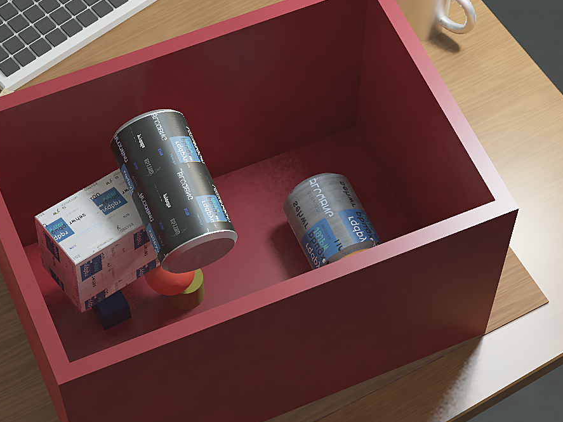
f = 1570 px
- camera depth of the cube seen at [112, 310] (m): 1.39
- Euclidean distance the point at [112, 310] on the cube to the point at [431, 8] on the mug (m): 0.44
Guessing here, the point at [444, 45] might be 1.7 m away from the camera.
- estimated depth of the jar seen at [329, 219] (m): 1.4
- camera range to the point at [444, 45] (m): 1.58
